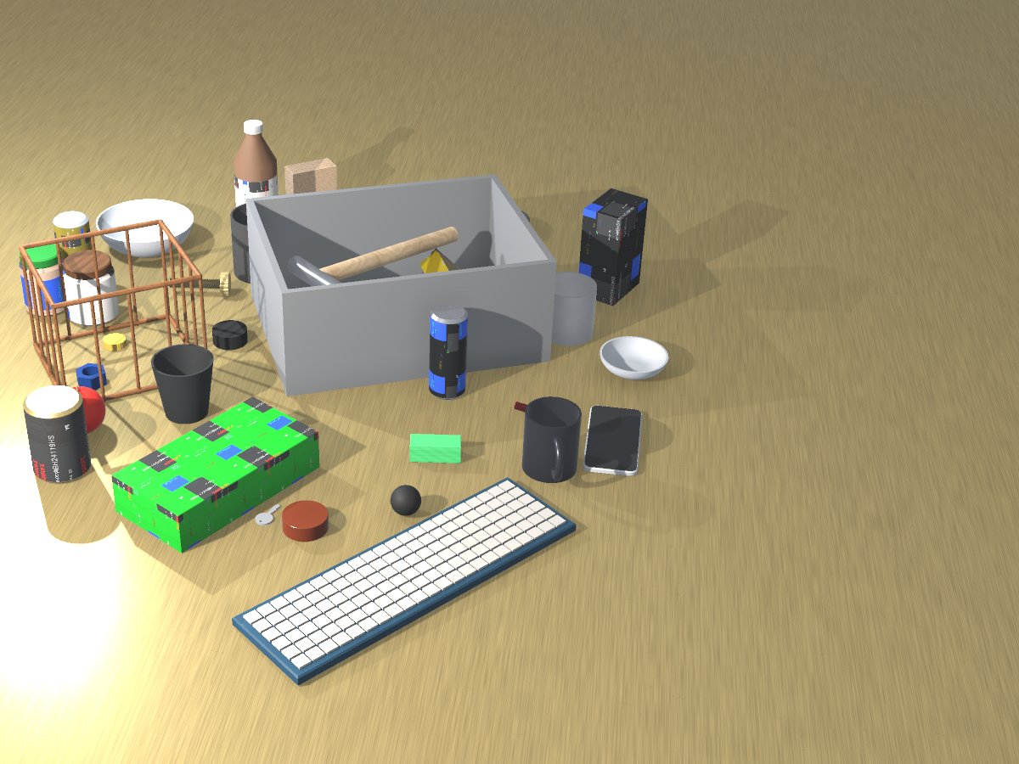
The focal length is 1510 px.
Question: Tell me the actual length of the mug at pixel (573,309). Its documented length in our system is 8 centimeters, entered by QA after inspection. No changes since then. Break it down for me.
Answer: Physical size = 8.0 cm (your figure)
So the length is 8.0 cm.
